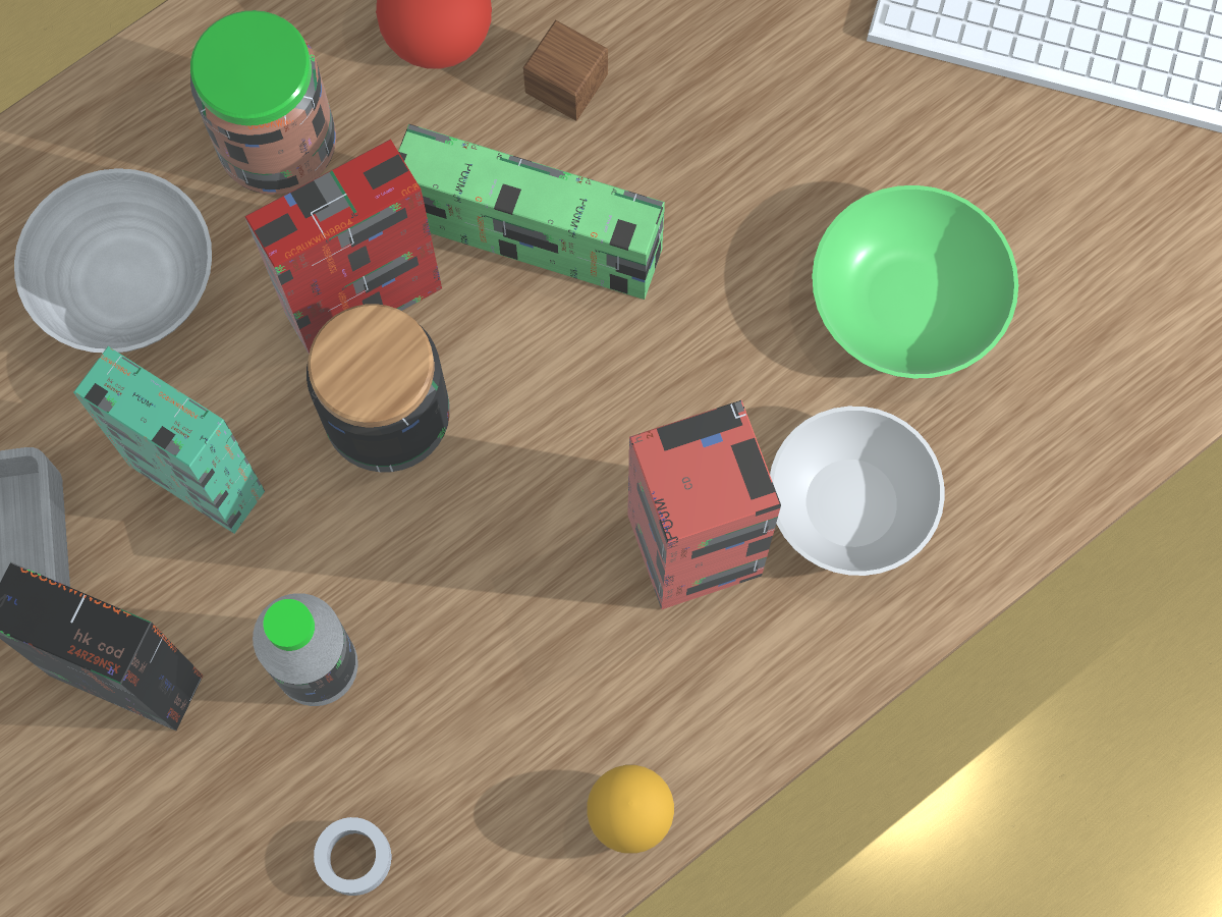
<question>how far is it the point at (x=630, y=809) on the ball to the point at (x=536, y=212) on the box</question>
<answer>1.3 ft</answer>
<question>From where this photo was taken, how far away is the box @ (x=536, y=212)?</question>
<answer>4.8 ft</answer>
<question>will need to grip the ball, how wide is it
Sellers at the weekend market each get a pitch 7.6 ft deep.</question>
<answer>0.2 ft</answer>
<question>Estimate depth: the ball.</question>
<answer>4.6 ft</answer>
